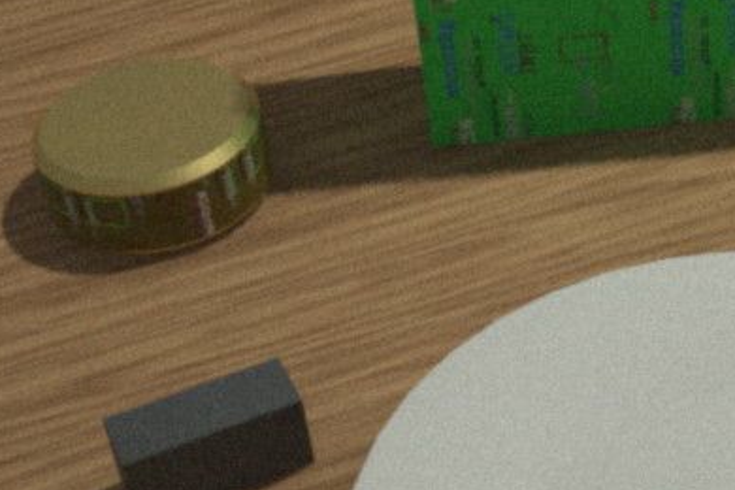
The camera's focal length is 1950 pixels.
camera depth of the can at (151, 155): 708 millimeters.
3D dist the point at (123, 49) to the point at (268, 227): 148 millimeters.
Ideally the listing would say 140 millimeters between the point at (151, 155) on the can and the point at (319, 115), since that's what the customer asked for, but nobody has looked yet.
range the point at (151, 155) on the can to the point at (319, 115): 92 millimeters.
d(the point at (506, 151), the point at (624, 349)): 136 millimeters.
